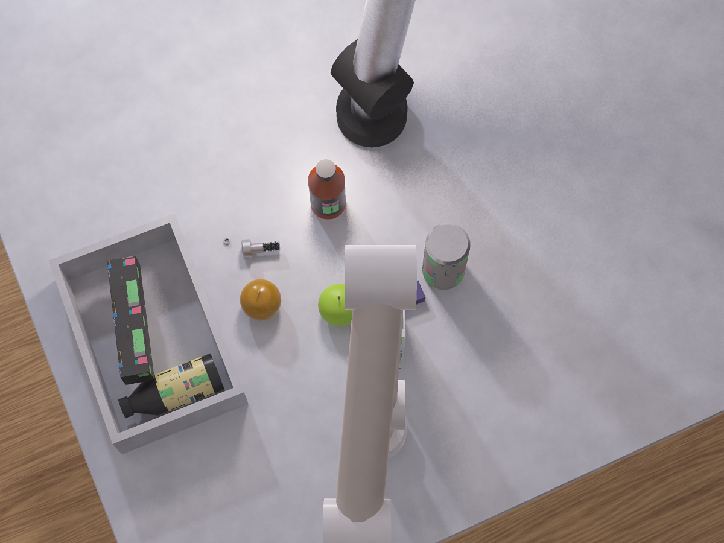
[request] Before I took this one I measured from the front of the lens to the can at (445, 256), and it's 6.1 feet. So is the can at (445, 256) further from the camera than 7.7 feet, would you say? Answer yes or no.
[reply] no
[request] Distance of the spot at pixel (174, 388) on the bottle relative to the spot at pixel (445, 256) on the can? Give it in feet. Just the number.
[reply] 1.4
